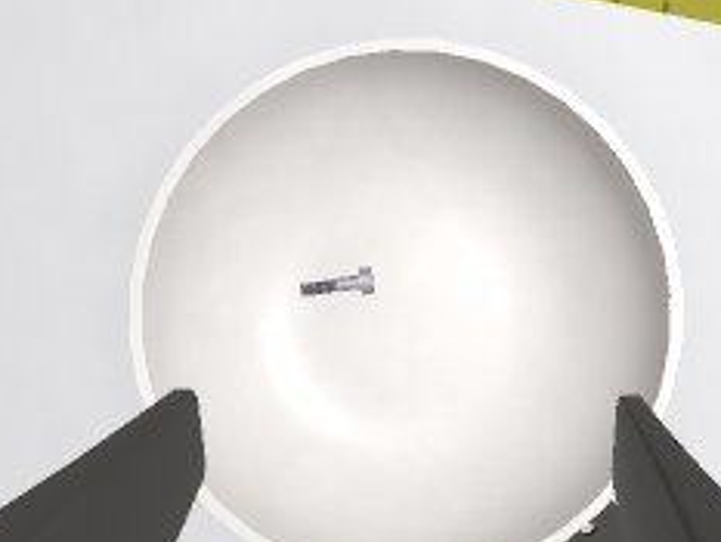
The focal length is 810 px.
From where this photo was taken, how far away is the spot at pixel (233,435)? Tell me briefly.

Estimated at 22.1 cm.

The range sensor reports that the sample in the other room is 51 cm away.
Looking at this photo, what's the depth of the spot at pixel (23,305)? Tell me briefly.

Approximately 24.5 cm.

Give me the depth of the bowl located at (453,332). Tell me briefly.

23.2 cm from the camera.

